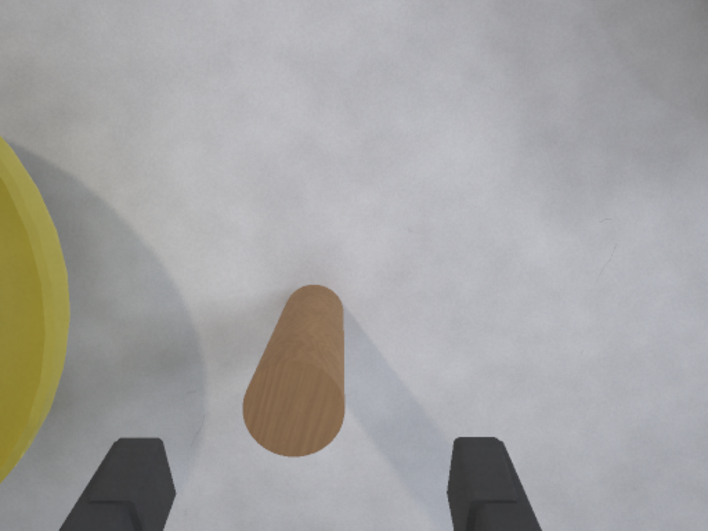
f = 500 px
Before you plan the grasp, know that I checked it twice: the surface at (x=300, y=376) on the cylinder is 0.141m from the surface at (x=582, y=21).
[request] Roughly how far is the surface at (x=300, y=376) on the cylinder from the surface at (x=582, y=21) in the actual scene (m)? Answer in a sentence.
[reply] The segment joining the surface at (x=300, y=376) on the cylinder and the surface at (x=582, y=21) has a length of 0.141m.
